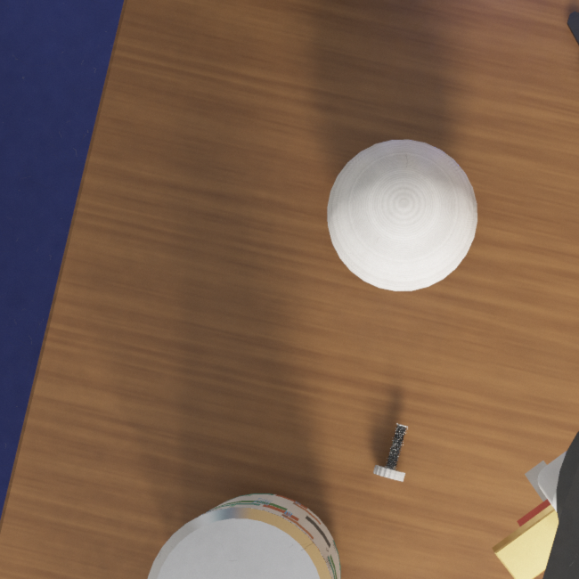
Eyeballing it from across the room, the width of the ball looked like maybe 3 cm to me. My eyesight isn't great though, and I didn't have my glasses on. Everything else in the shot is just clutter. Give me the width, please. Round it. 6 cm wide.
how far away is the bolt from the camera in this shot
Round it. It's about 63 cm away.
